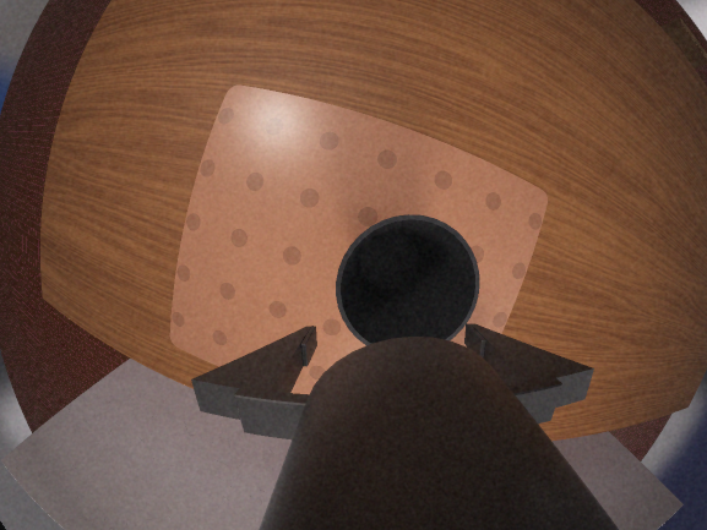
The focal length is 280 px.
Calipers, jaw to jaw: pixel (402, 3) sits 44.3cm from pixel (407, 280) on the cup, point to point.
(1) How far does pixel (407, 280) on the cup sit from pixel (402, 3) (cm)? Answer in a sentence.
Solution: I get 44.3 centimetres.
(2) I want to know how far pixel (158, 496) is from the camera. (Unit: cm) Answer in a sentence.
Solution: It's 41.5 centimetres away.
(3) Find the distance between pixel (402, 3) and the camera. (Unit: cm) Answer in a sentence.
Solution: The camera is 30.6 centimetres from pixel (402, 3).
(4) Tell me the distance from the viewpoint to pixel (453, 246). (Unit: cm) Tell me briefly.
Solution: 24.2 centimetres from the camera.
